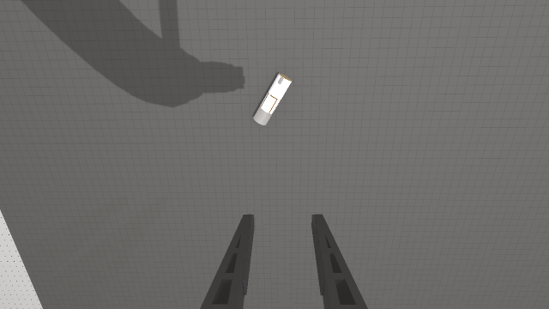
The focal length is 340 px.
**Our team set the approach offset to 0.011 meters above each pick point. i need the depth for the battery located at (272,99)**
That's 0.408 meters.

